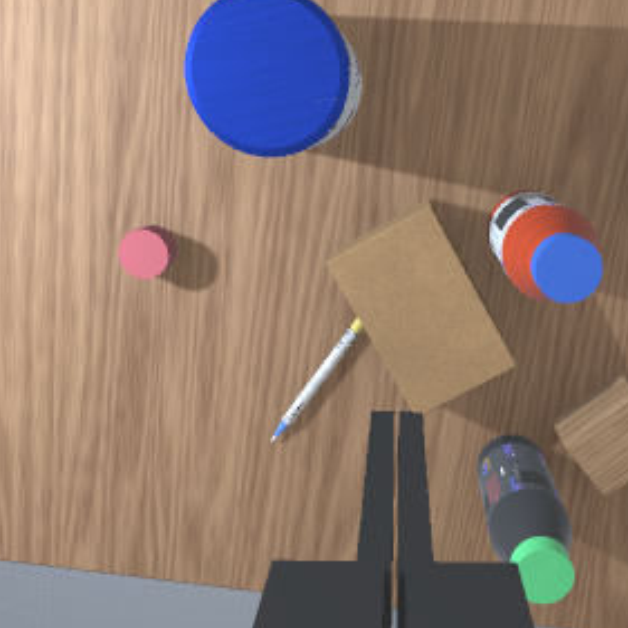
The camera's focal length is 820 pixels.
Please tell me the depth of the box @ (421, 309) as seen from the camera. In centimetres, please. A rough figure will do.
Around 46 cm.
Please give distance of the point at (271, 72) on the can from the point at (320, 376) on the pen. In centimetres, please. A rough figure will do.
Around 20 cm, point to point.
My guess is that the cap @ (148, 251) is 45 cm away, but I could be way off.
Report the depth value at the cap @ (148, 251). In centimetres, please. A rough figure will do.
Roughly 49 cm.
